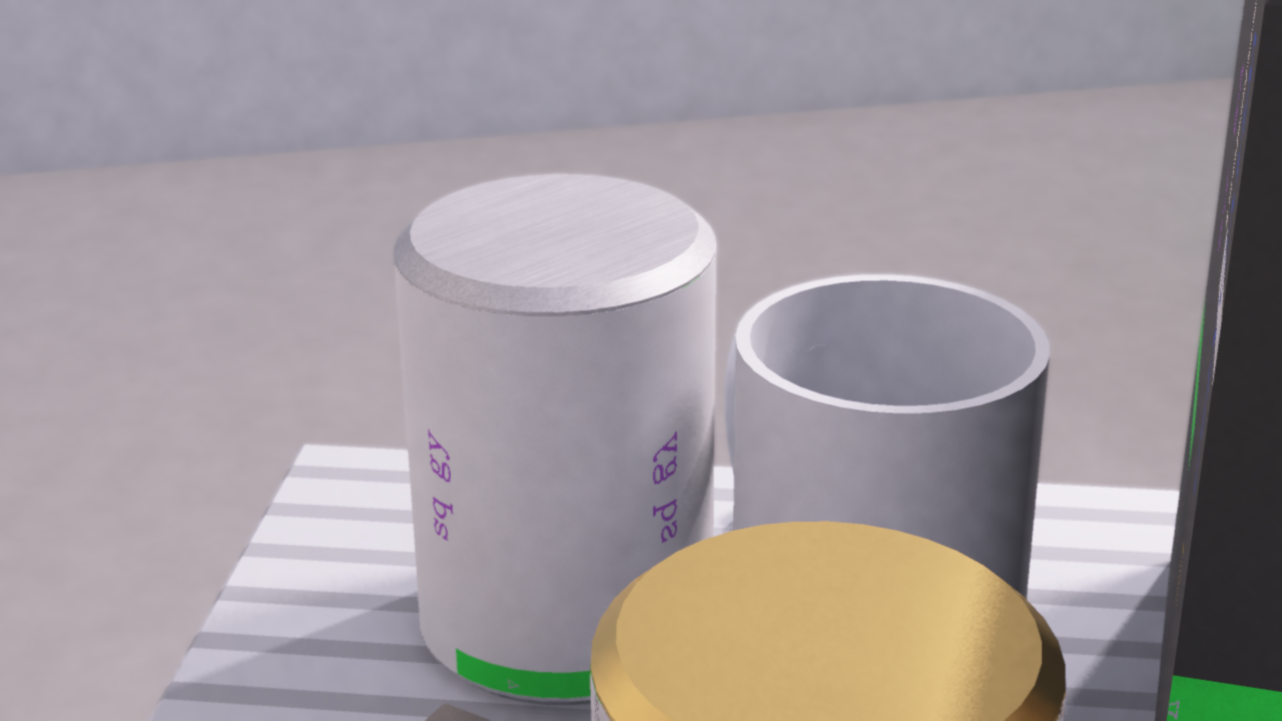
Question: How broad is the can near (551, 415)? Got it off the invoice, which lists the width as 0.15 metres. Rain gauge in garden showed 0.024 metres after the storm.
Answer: 0.15 metres

